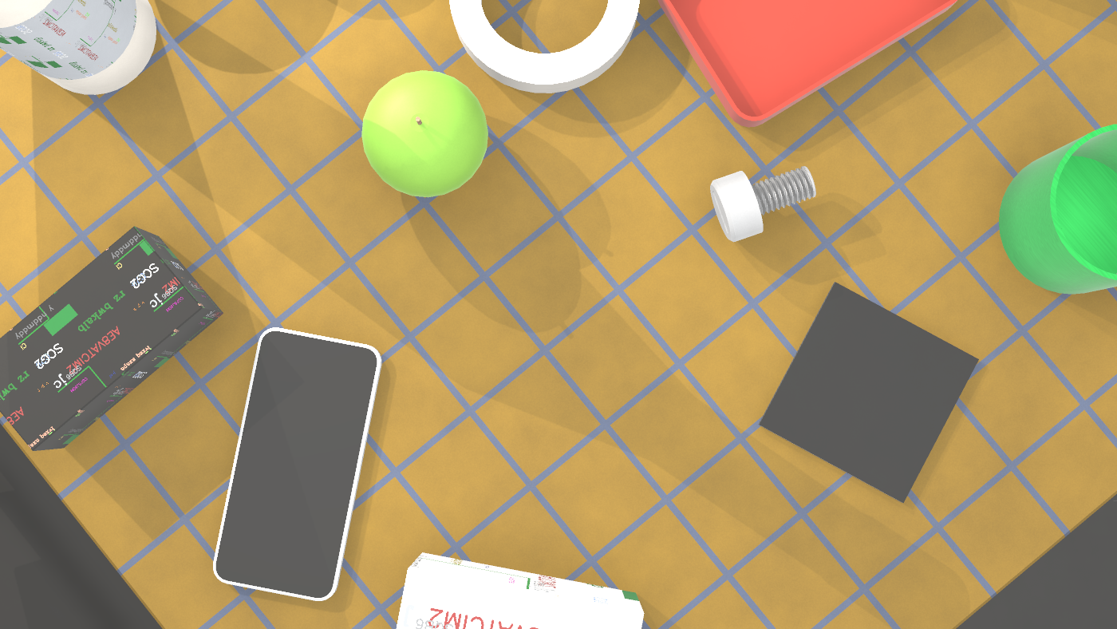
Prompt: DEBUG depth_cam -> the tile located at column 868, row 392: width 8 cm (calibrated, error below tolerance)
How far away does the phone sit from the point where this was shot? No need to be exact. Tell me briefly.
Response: Depth: 68 cm.

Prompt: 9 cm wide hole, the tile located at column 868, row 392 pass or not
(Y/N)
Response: Y

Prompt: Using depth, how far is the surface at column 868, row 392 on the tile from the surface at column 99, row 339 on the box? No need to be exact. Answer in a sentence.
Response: I get 37 cm.

